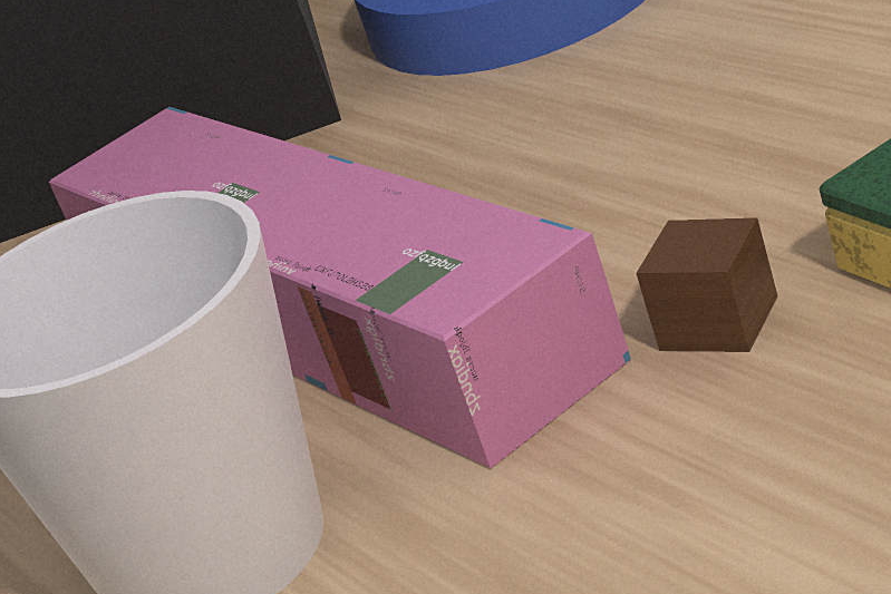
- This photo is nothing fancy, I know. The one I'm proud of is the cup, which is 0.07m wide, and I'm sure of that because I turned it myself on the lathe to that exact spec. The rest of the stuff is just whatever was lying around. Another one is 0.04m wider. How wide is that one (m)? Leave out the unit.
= 0.11
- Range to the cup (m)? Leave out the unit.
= 0.399
